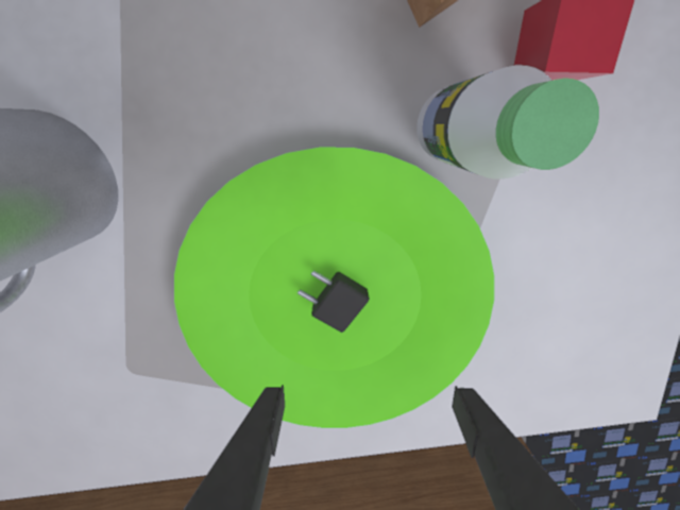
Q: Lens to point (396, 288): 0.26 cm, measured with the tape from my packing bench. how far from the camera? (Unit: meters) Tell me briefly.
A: That 0.26 cm doesn't fit this picture. I'd estimate 0.256 m.
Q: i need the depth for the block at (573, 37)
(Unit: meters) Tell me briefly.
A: It's about 0.167 m away.
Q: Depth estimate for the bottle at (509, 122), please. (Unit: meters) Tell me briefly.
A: It's 0.117 m away.
